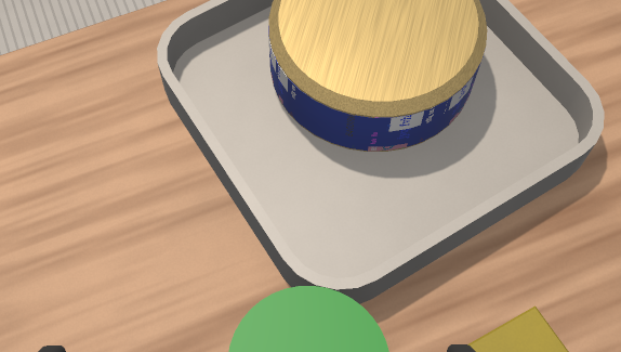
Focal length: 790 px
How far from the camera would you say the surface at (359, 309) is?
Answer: Roughly 26.9 cm.
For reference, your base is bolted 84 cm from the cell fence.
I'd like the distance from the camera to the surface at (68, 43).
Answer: About 34.7 cm.
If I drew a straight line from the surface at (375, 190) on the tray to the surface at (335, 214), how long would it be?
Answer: Just about 1.9 cm.
